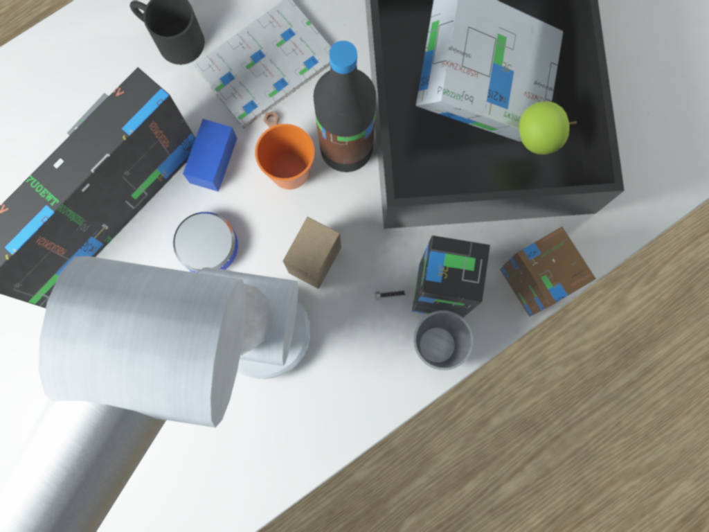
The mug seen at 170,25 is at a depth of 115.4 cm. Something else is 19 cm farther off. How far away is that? 134.4 cm
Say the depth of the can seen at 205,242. 106.4 cm
